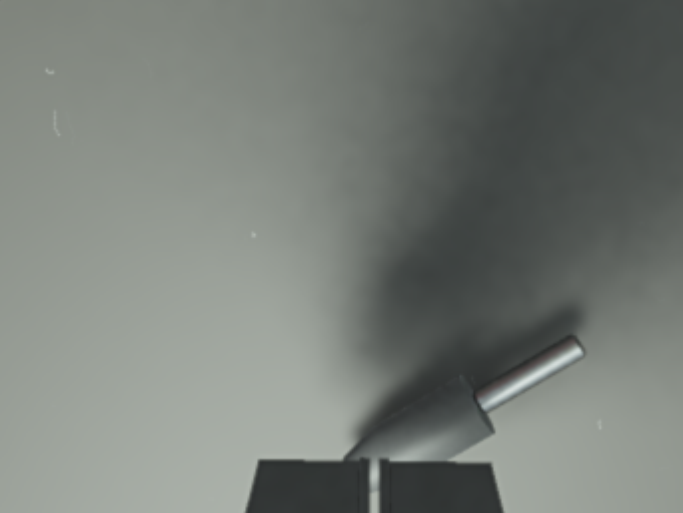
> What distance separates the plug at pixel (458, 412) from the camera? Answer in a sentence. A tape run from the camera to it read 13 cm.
The camera depth at the plug at pixel (458, 412) is 13 cm.
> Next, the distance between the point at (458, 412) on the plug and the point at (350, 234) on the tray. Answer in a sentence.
A straight line from the point at (458, 412) on the plug to the point at (350, 234) on the tray would be 3.8 cm long.
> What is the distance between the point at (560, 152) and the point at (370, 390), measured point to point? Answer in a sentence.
Between the point at (560, 152) and the point at (370, 390), the distance is 5.7 cm.
